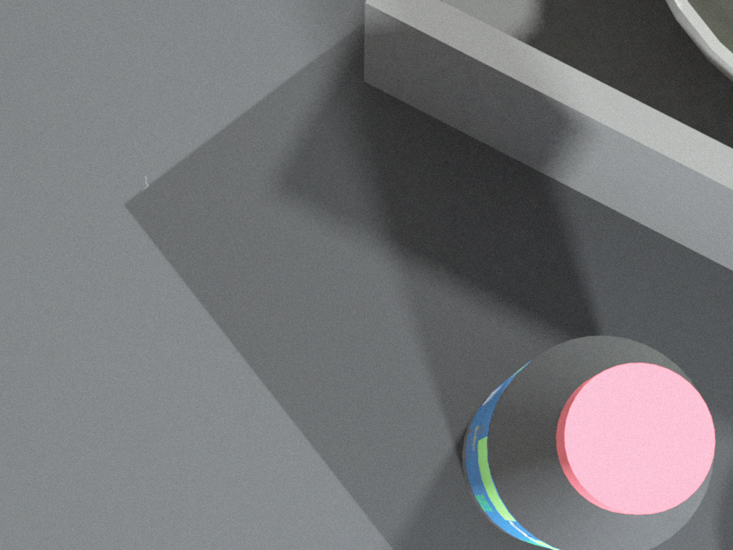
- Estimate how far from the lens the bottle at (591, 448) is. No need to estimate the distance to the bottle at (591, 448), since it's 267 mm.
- 267 mm
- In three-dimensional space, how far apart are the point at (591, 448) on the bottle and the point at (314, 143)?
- 165 mm
